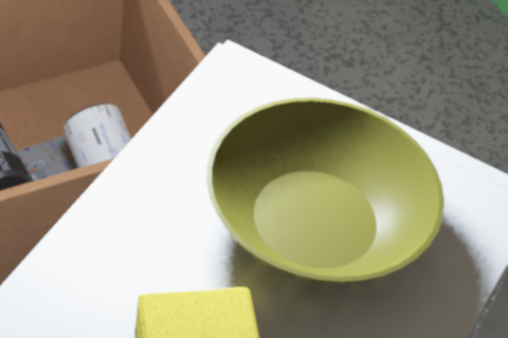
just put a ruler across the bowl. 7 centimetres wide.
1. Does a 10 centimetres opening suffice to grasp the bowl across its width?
yes
